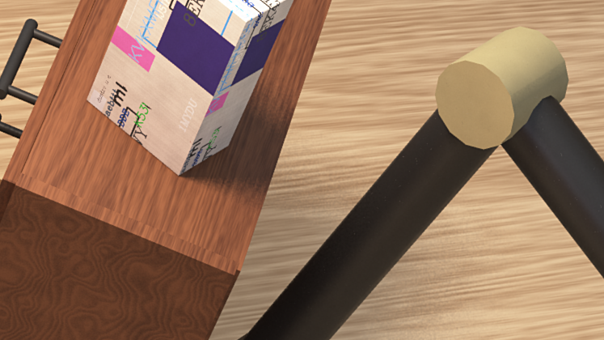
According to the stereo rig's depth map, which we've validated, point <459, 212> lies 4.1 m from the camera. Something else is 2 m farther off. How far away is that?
6.1 m
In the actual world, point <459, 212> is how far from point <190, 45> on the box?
approx. 1.04 m
